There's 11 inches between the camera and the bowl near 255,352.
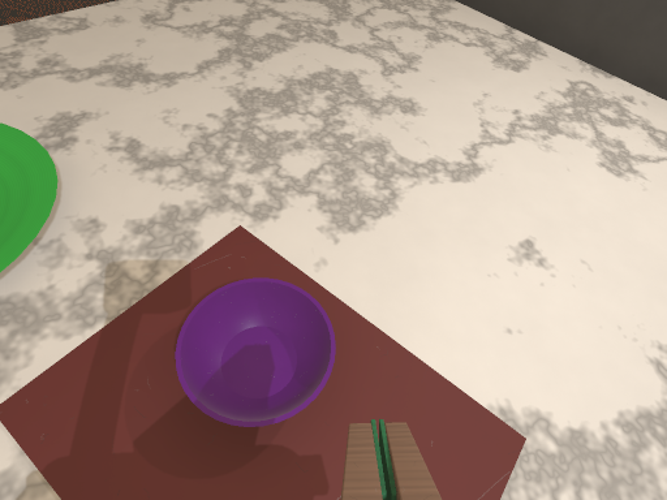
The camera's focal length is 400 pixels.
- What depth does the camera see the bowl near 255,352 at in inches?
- 11 inches.
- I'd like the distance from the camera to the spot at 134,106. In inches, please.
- 17.2 inches.
